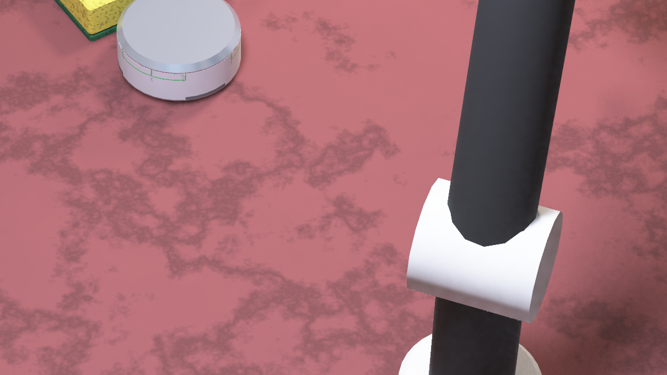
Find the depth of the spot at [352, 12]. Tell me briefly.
1.88m, roughly.
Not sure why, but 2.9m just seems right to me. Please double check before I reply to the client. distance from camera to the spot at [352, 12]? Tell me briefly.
The depth is 1.88m.
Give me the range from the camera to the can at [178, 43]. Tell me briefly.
I'd say 1.8m.
